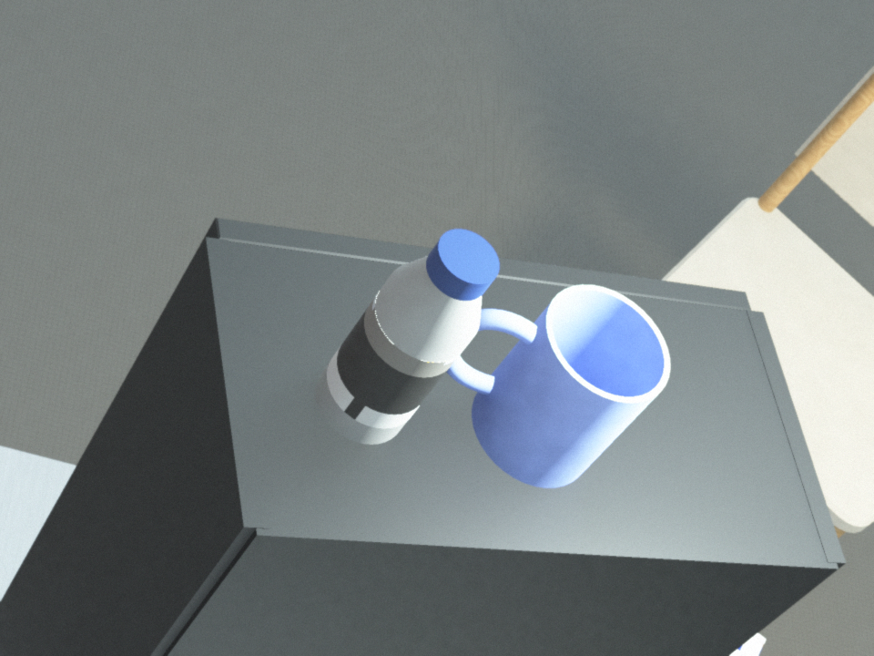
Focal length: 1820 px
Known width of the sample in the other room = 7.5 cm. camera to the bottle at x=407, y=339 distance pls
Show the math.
Physical size ≈ 4.7 cm
Endpoints: (369, 304), (451, 365)
Size in pixels = sqrt((451 - 369)^2 + (365 - 304)^2) = 102 px
Depth = focal length * physical size / size in pixels = 1820 * 4.7 / 102 = 83.9 cm
